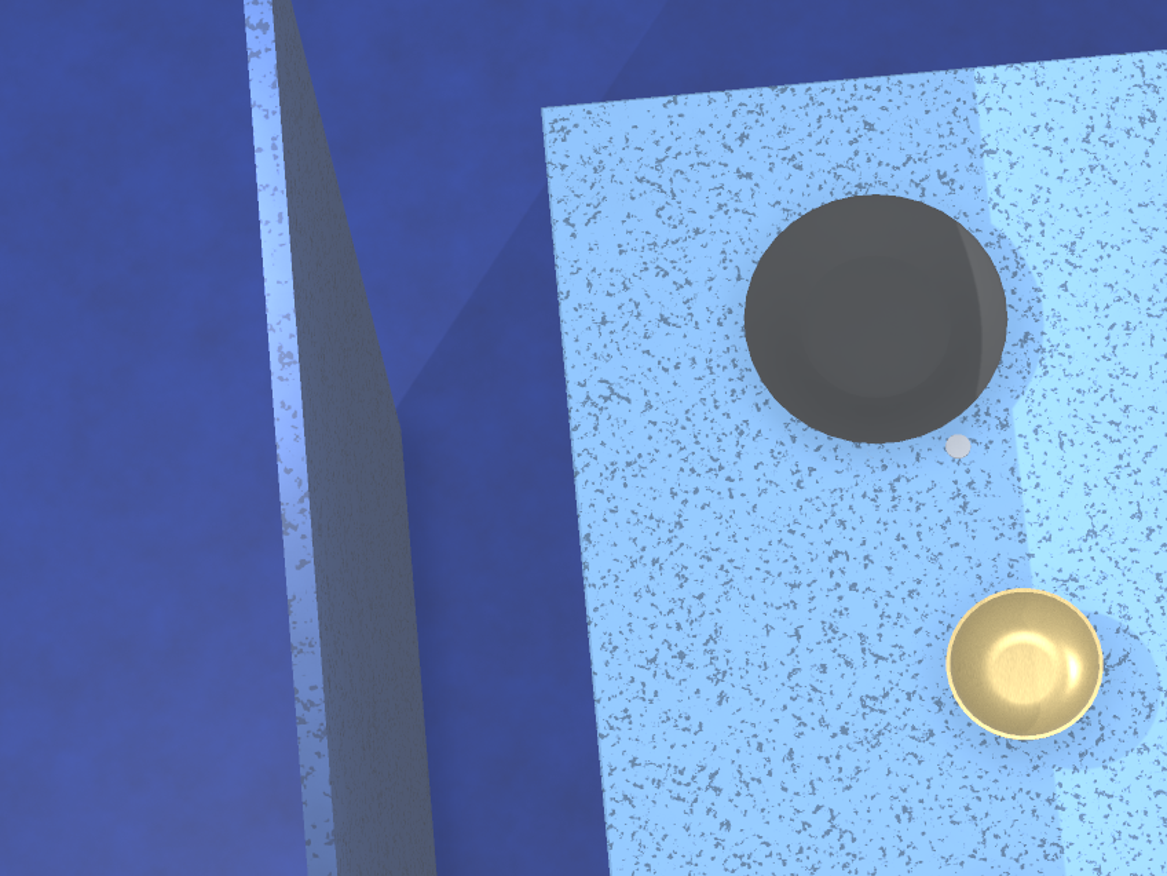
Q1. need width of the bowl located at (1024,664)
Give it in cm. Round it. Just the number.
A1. 12

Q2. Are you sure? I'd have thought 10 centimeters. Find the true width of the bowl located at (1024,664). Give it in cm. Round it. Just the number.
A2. 12

